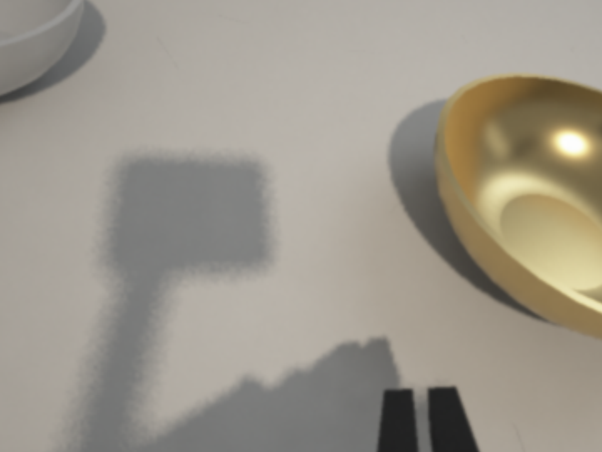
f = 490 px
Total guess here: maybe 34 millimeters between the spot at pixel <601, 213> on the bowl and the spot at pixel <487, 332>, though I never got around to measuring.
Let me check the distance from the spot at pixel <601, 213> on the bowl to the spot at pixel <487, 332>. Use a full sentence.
Taking depth into account, the spot at pixel <601, 213> on the bowl and the spot at pixel <487, 332> are 98 millimeters apart.
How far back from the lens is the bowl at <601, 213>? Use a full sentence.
Relative to the camera, the bowl at <601, 213> sits at a depth of 215 millimeters.
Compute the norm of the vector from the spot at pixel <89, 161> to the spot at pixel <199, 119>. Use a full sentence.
The Euclidean distance from the spot at pixel <89, 161> to the spot at pixel <199, 119> measures 49 millimeters.
